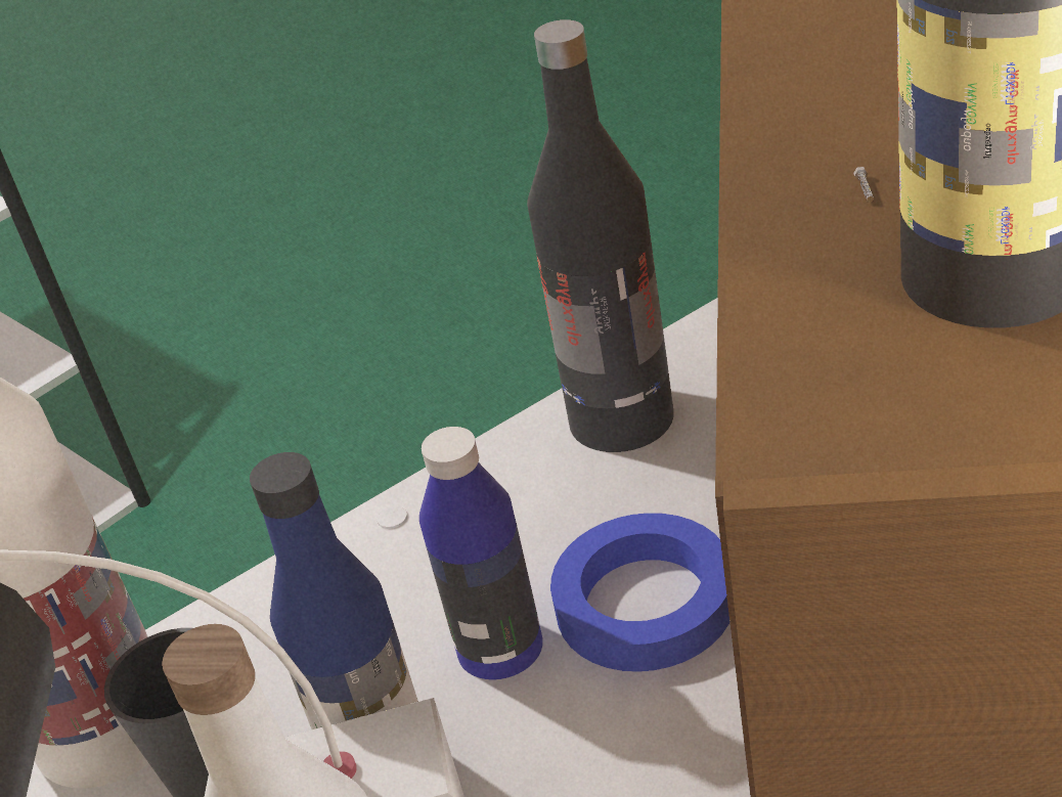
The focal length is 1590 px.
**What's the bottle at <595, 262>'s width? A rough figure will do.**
0.07 m

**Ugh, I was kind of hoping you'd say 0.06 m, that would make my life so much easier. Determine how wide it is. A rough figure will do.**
0.07 m

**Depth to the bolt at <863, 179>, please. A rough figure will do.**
0.83 m

